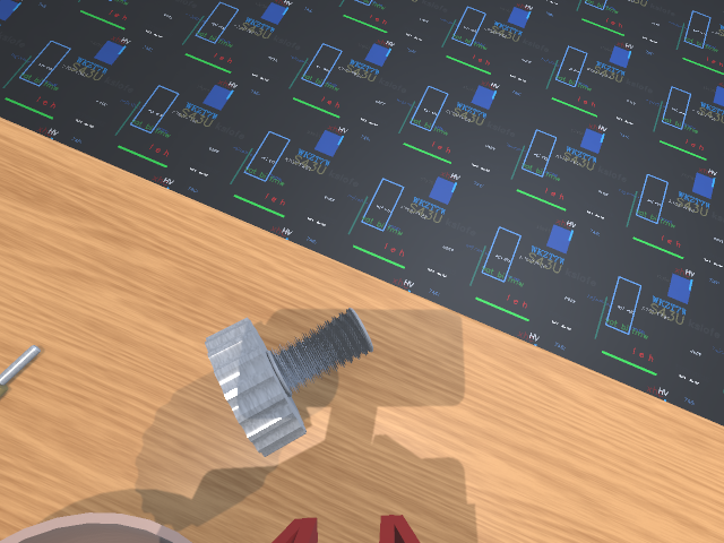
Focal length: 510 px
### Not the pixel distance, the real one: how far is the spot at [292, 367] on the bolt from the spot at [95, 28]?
61 inches

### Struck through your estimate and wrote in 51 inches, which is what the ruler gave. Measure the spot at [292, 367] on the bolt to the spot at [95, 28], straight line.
51 inches

